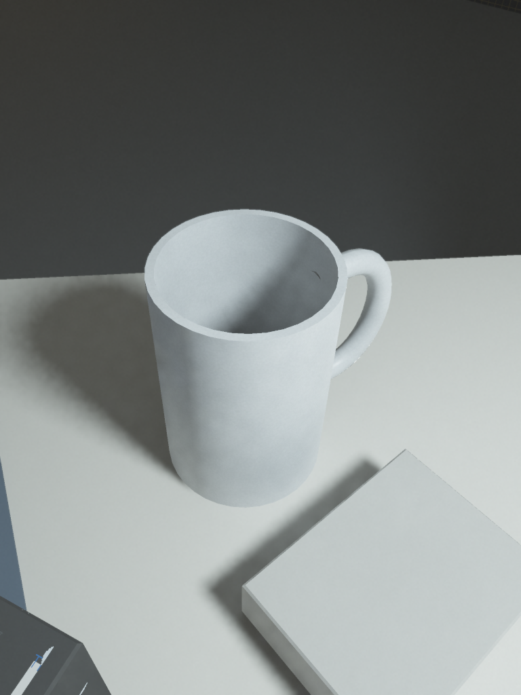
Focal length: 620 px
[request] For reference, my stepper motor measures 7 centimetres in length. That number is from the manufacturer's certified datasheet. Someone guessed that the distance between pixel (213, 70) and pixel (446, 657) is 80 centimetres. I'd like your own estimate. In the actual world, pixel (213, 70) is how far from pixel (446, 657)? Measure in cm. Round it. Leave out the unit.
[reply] 211
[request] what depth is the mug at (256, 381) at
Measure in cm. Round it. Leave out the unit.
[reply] 19
